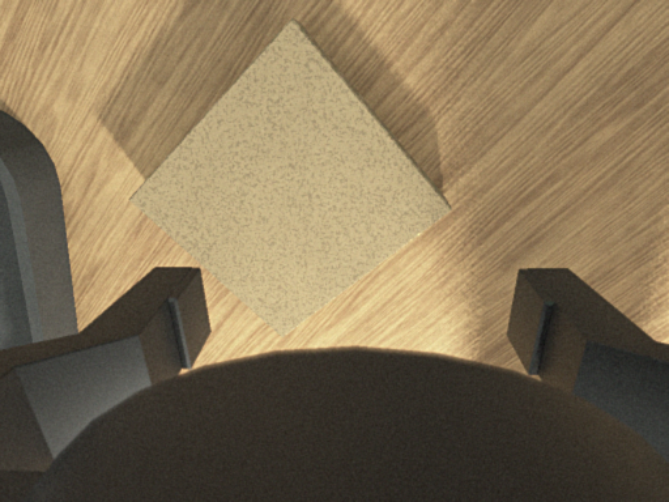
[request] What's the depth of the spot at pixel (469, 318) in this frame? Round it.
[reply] 10 inches
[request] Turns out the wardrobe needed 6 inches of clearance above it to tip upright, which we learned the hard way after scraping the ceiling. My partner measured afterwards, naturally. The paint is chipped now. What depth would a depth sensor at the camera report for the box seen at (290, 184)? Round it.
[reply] 8 inches
